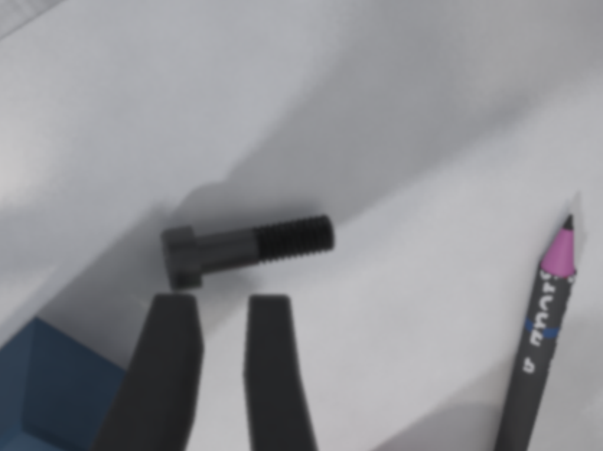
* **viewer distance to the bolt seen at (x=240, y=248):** 13 centimetres
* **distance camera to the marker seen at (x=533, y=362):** 19 centimetres
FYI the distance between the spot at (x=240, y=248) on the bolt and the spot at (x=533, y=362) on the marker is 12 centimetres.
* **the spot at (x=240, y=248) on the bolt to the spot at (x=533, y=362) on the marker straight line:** 12 centimetres
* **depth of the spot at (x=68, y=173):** 13 centimetres
